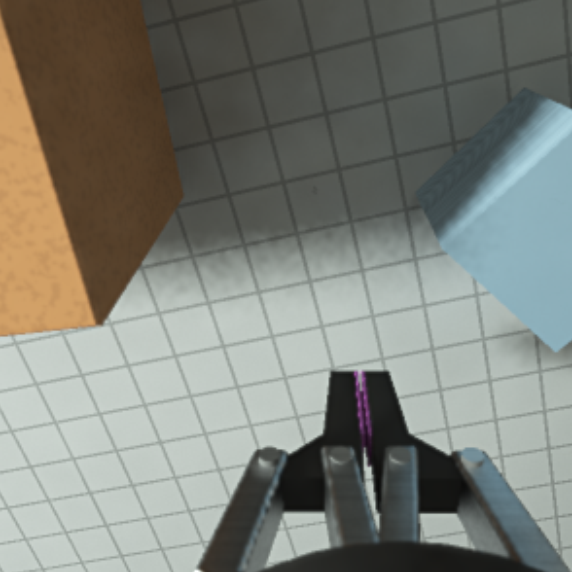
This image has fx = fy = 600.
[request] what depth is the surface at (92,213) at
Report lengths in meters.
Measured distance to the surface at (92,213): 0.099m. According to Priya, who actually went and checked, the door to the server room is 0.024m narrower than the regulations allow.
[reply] 0.099m
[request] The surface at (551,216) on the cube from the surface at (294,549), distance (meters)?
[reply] ~0.151m
